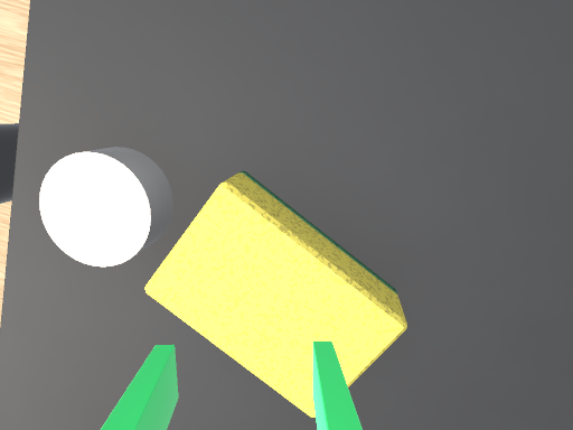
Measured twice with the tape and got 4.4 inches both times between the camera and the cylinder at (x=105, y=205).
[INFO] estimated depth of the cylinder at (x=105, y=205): 4.4 inches
